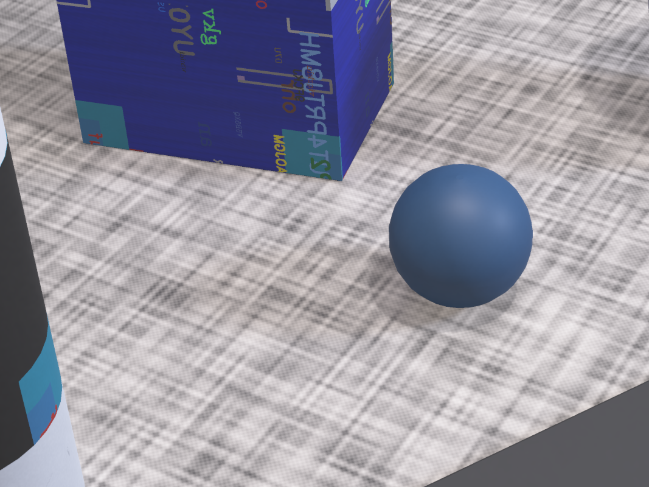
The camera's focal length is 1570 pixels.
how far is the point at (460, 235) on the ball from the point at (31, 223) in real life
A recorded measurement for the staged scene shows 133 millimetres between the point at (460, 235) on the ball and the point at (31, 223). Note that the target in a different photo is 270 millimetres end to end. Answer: 133 millimetres.
